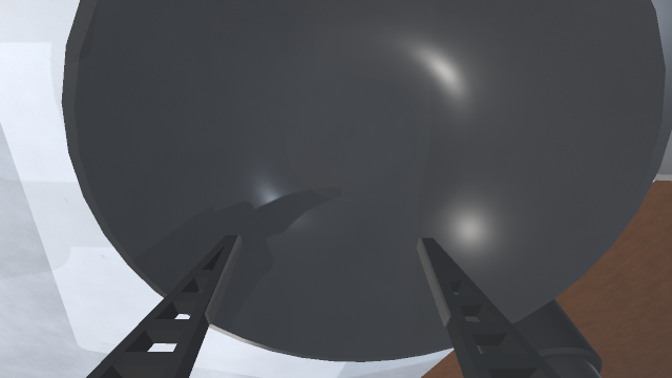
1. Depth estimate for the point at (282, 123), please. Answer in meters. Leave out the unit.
0.141
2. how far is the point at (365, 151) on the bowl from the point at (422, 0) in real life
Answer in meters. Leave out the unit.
0.072
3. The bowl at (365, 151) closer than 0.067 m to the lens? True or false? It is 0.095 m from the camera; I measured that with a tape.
False
